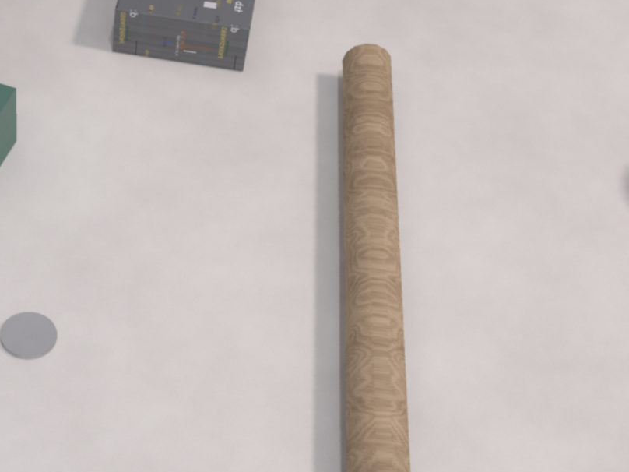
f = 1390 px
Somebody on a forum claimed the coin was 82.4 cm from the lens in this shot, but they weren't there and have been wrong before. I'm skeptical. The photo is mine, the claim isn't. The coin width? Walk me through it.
Distance ~ 59.2 cm
Opposite edges: (0, 335), (57, 335)
Span in the image = 57 - 0 = 57 px
Physical span = distance * span in the image / focal length = 59.2 * 57 / 1390 = 2.4 cm
